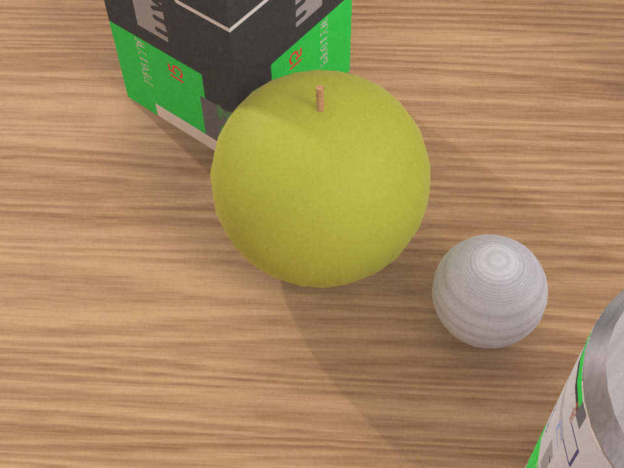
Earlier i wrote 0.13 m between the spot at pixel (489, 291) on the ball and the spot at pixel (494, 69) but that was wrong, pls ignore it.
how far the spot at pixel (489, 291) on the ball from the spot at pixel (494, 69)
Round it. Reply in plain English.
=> Looks like 0.15 m.
